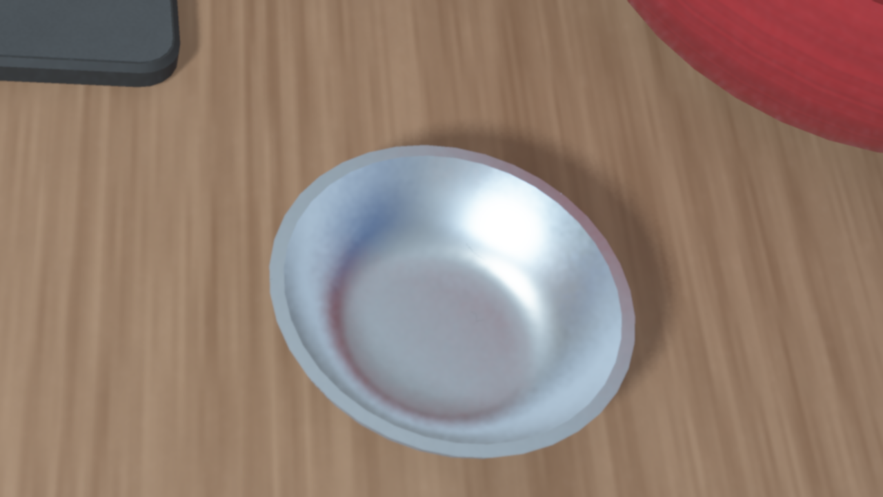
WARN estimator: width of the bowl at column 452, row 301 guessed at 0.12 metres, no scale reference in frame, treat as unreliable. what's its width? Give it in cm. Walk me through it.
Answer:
Distance ≈ 35.1 cm
Opposite edges: (283, 218), (619, 386)
Size in the image = √((619 − 283)² + (386 − 218)²) = 376 px
Focal length ≈ 1670 px
Physical size = distance × size in the image / focal length = 35.1 × 376 / 1670 = 7.9 cm
